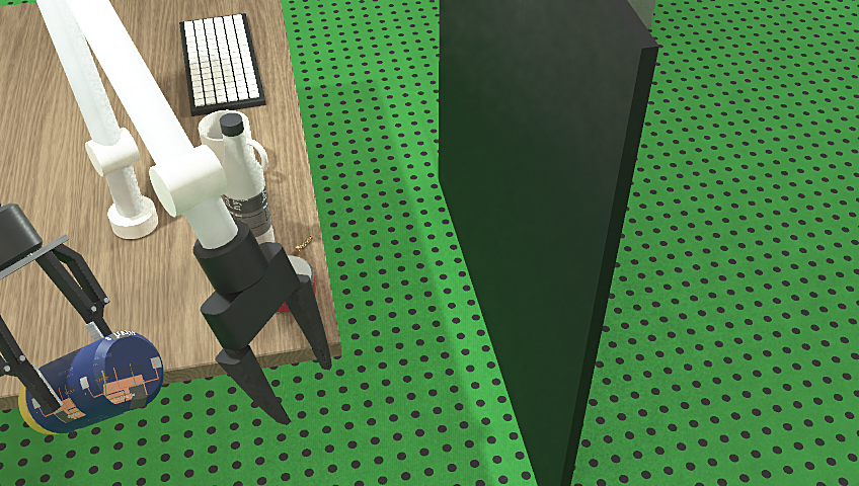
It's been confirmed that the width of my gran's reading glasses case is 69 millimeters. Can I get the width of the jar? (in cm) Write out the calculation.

Distance: about 73.2 cm
Opposite edges: (77, 351), (104, 419)
Size in the image = sqrt((104 - 77)^2 + (419 - 351)^2) = 73 px
Focal length: about 920 px
Physical size = distance * size in the image / focal length = 73.2 * 73 / 920 = 5.8 cm
